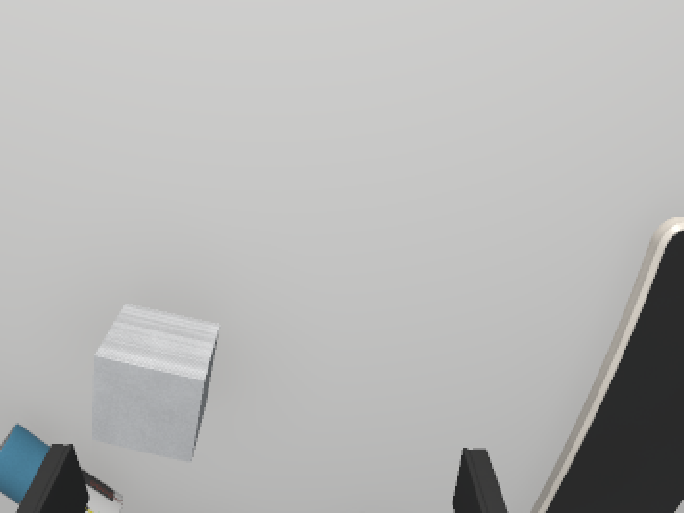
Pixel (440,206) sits 17 centimetres from the camera.
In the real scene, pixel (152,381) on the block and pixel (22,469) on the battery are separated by 7.7 centimetres, point to point.
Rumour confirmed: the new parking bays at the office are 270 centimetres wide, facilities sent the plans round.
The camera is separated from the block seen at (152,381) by 15.3 centimetres.
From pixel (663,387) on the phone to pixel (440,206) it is 11 centimetres.
